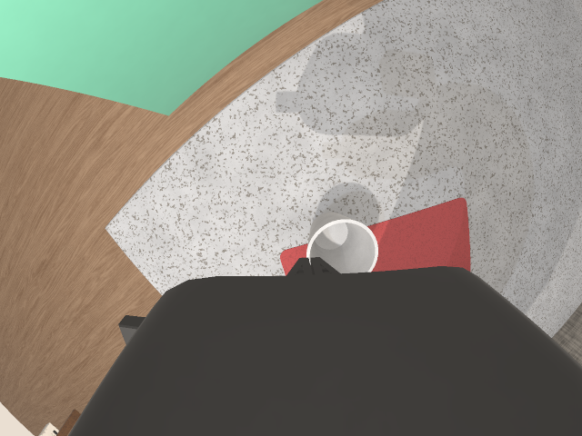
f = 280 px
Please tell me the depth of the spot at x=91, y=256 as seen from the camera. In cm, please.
109.2 cm
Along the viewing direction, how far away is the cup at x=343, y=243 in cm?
31.6 cm
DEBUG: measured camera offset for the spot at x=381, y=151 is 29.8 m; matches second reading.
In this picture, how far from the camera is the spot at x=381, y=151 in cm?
It looks closer to 29.8 cm, so I'd double-check that 29.8 m.
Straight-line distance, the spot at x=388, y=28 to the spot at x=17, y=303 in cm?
229 cm
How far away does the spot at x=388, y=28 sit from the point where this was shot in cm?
26.3 cm
